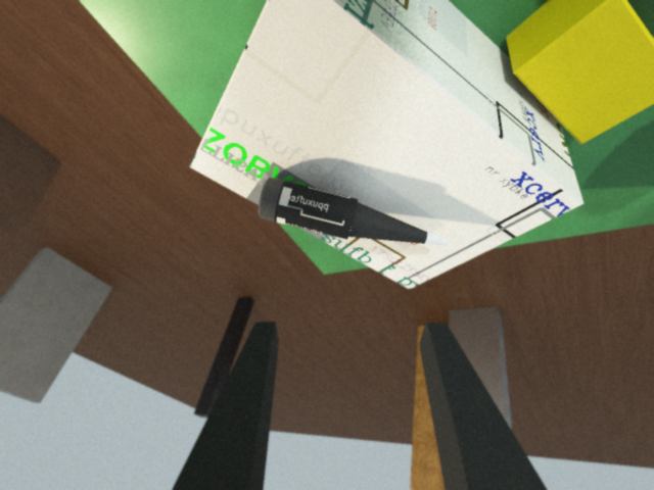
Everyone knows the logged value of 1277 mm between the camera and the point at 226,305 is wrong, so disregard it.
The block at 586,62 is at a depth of 148 mm.
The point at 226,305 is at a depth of 2295 mm.
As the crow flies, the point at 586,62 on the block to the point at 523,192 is 56 mm.
